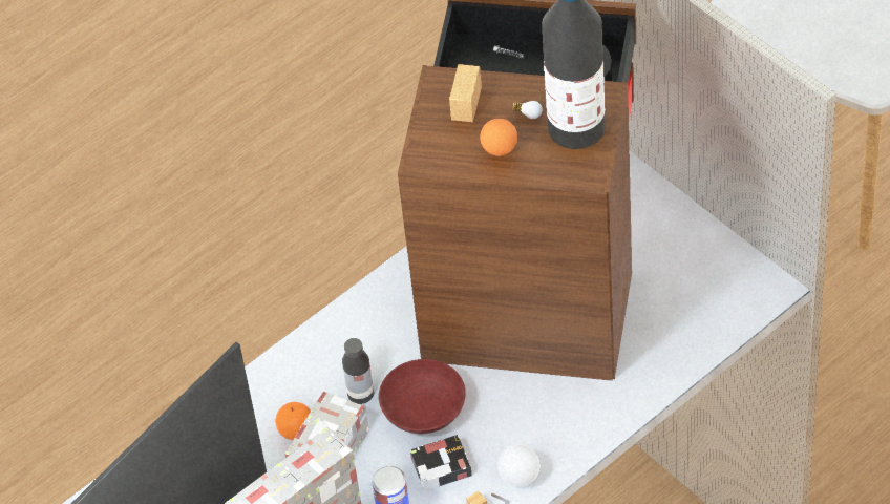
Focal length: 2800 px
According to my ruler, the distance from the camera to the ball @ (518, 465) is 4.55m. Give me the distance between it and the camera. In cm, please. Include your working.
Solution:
Depth = 455.0 cm, as given
So the depth is 455.0 cm.
